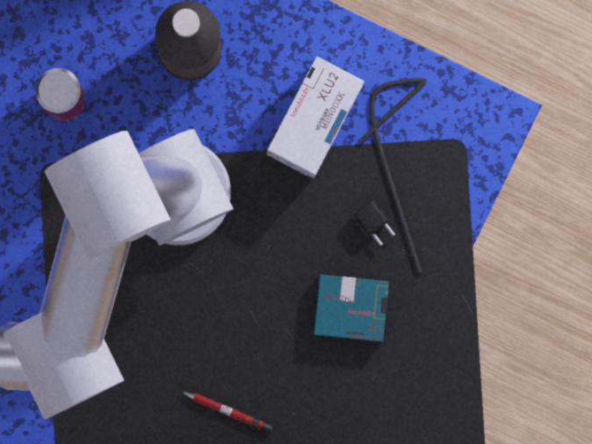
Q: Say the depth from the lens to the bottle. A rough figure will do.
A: Estimated at 364 cm.
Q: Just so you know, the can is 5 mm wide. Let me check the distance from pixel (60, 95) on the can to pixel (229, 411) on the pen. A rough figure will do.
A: Just about 44 cm.
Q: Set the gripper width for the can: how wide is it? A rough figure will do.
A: I think there's been a mix-up: it looks like 5 cm, not 5 mm.
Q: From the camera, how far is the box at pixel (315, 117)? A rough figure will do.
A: The depth is 381 cm.
